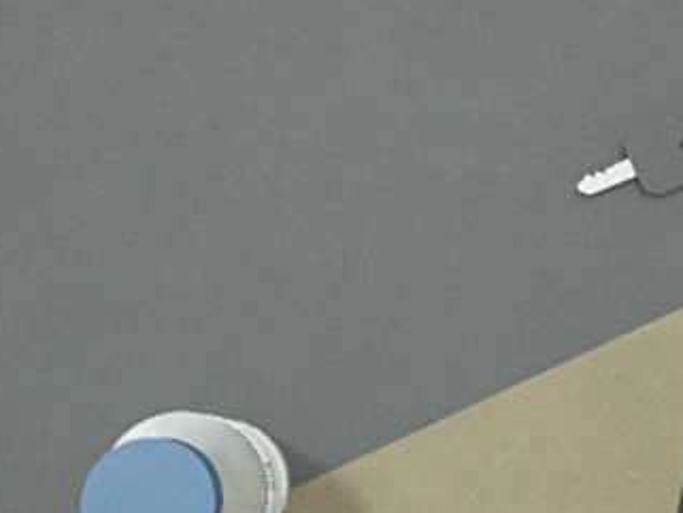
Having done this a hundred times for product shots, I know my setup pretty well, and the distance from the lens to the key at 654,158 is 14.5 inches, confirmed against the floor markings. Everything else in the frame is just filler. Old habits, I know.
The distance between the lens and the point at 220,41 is 15.2 inches.
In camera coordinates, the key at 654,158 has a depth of 14.5 inches.
